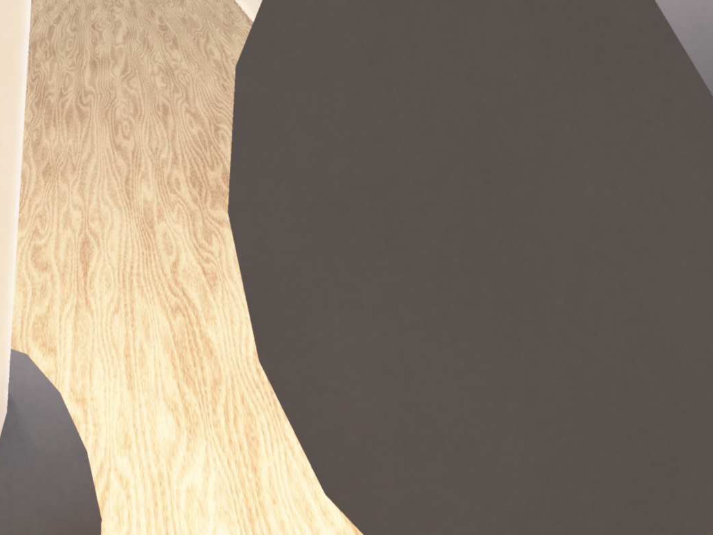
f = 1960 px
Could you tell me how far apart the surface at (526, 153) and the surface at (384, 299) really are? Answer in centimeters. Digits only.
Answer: 3.3
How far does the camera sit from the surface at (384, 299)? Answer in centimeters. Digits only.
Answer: 23.8
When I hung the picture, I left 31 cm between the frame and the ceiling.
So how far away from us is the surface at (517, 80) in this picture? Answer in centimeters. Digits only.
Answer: 21.2
